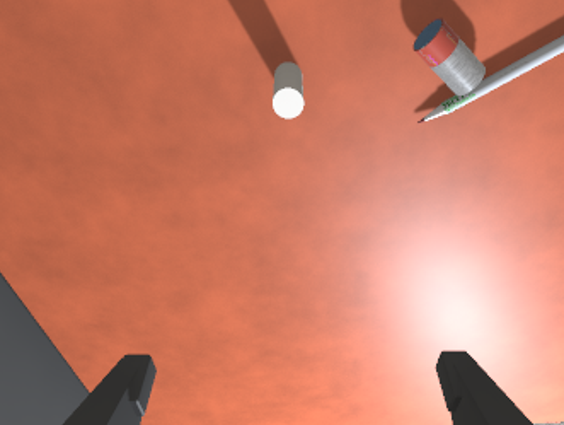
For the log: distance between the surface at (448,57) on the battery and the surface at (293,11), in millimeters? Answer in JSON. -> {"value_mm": 112}
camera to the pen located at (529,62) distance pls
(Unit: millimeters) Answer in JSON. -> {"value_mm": 319}
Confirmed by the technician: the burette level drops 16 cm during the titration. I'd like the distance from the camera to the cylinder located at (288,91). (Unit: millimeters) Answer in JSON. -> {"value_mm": 294}
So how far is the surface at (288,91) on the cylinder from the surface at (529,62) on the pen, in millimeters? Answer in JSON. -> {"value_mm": 182}
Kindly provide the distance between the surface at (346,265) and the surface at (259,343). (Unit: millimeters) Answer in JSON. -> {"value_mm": 170}
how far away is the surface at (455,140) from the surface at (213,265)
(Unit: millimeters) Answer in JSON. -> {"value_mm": 267}
